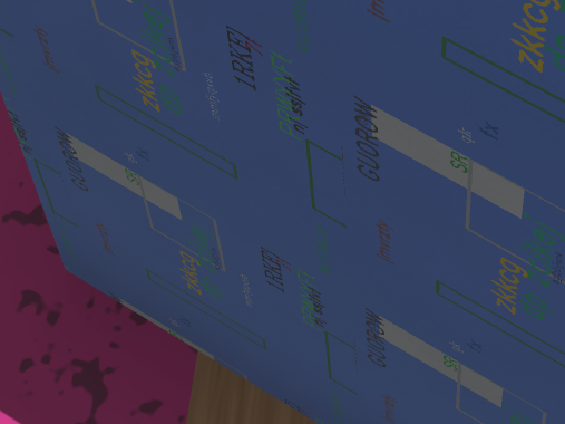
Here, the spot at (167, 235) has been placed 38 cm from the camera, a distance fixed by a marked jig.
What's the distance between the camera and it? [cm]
38 centimeters.

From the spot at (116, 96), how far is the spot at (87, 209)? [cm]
6.3 centimeters.

